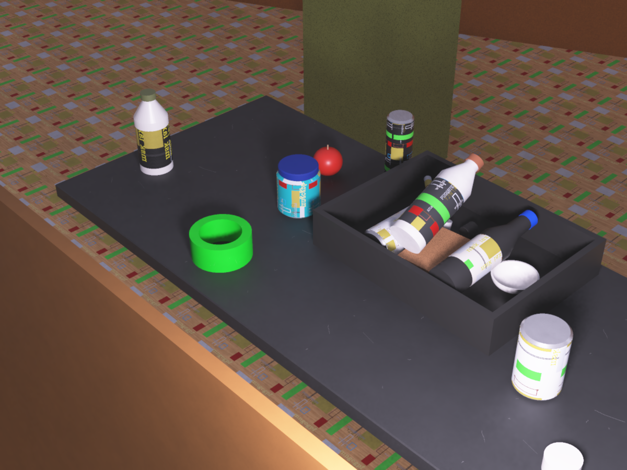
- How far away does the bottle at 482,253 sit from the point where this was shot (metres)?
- Estimated at 1.5 metres.
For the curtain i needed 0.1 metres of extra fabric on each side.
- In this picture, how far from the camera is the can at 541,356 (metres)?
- Somewhere near 1.3 metres.
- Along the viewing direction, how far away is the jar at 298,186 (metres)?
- The jar at 298,186 sits about 1.68 metres away.
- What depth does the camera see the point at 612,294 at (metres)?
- Estimated at 1.55 metres.
